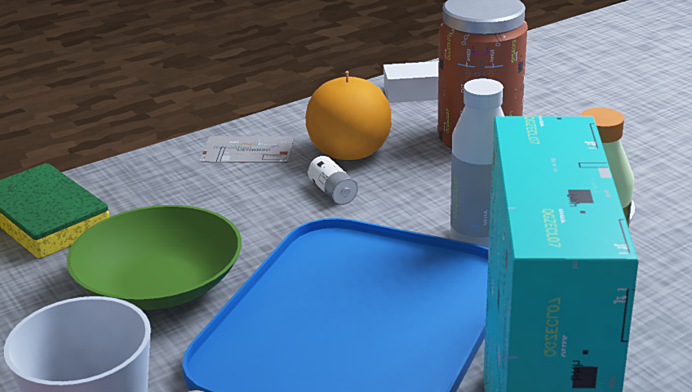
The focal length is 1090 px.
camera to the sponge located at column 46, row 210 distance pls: 37 in, roughly.
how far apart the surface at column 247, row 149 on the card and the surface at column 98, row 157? That's roughly 73 in.
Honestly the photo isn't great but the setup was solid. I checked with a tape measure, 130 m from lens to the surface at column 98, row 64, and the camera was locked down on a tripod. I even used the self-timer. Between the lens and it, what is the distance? About 133 in, going by the photo. Is 130 m a typo?
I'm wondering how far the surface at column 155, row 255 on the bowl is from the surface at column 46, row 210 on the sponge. ~4 in
